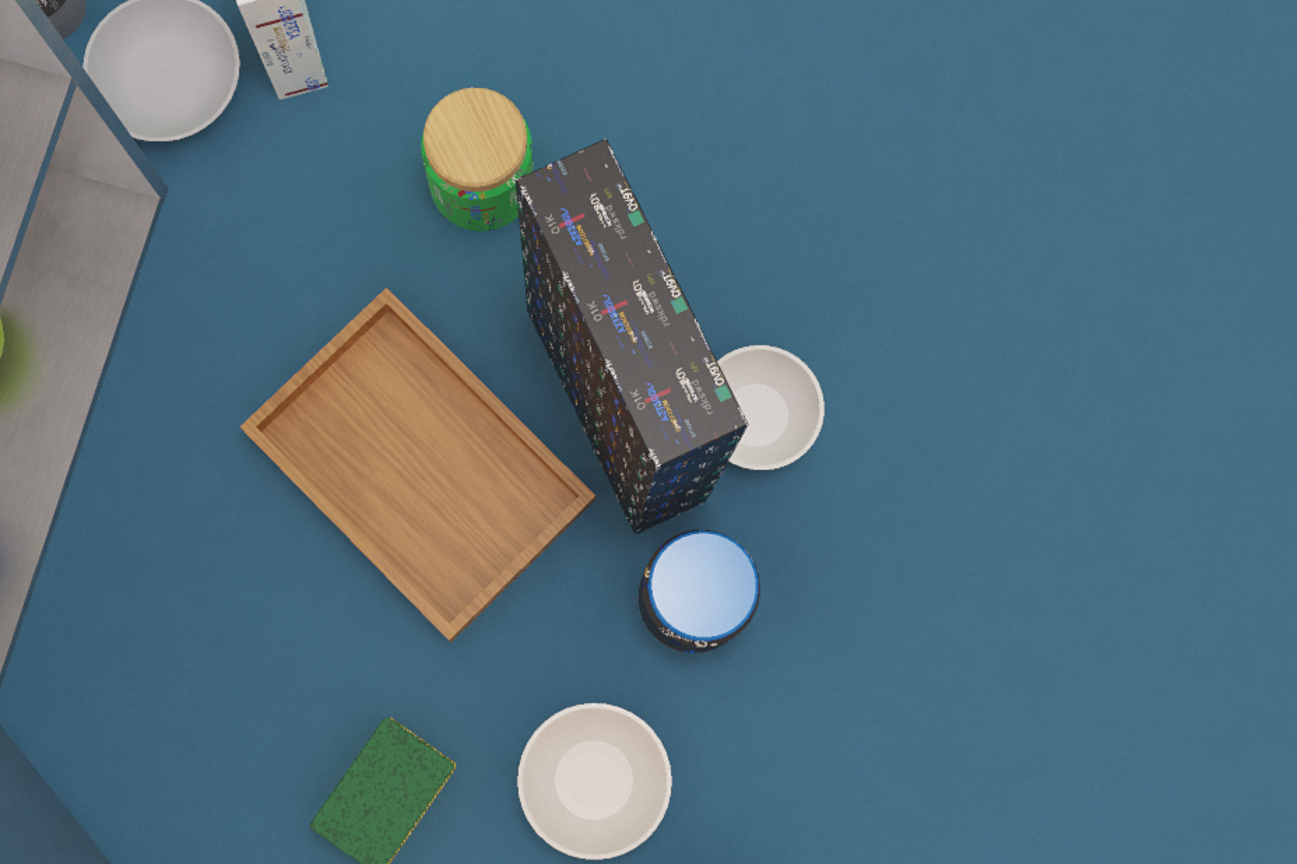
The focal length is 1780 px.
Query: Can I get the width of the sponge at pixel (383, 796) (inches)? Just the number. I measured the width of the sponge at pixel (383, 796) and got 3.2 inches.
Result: 3.2
